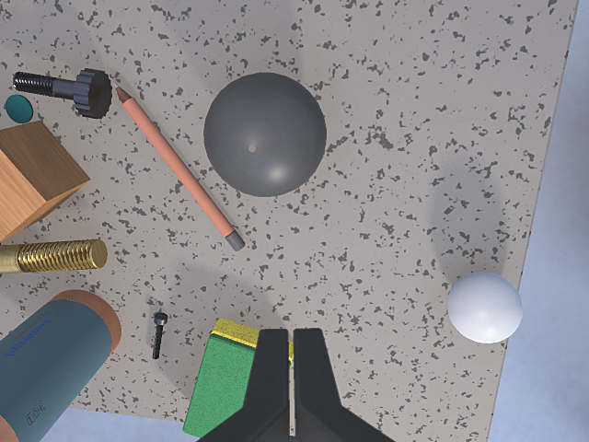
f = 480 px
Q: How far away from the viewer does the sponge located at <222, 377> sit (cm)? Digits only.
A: 33.2
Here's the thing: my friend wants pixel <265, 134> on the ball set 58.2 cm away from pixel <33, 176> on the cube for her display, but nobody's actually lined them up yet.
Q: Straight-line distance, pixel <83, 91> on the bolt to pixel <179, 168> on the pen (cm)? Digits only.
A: 7
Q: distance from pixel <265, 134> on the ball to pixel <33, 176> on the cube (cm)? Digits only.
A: 14.9
